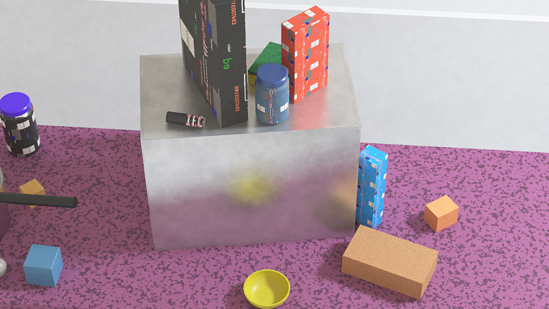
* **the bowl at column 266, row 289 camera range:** 2.21 metres
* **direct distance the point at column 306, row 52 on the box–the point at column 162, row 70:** 0.31 metres
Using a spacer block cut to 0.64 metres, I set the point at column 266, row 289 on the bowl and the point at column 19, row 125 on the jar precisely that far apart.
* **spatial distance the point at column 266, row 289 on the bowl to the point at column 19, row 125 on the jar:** 0.64 metres
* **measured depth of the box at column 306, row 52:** 2.06 metres
